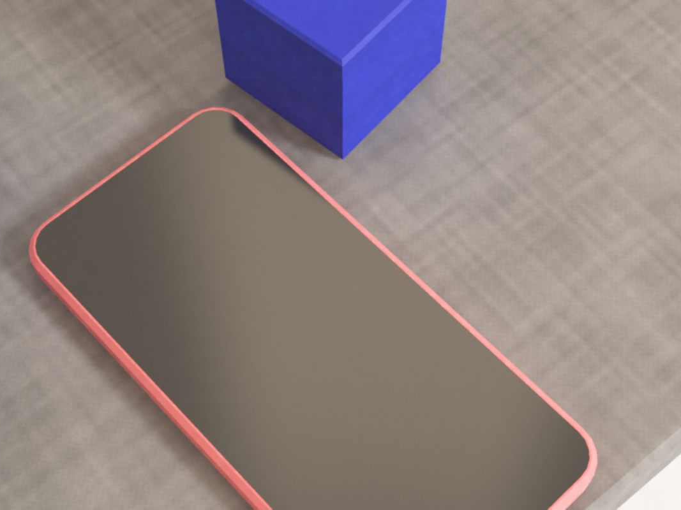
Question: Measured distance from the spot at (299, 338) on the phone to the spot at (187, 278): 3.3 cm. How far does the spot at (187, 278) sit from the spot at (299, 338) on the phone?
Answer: 3.3 cm

